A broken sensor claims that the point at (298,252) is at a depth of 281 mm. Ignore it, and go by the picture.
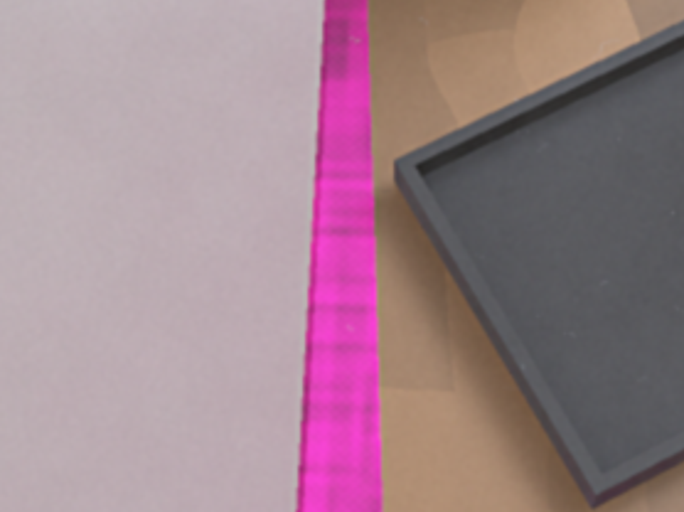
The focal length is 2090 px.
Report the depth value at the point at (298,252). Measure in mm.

1285 mm

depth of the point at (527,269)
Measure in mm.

507 mm

